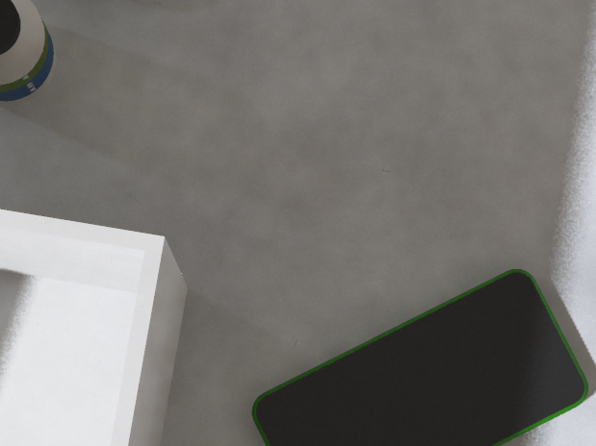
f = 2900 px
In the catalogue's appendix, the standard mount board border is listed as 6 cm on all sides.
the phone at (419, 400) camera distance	141 cm
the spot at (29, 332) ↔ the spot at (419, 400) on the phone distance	19 cm
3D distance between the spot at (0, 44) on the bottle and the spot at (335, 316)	22 cm
